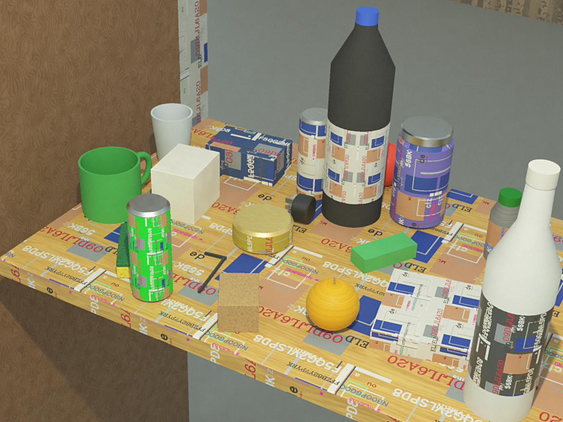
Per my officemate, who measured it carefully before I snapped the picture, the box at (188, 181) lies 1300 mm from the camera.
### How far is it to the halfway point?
650 mm.

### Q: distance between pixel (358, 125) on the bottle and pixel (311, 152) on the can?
About 117 mm.

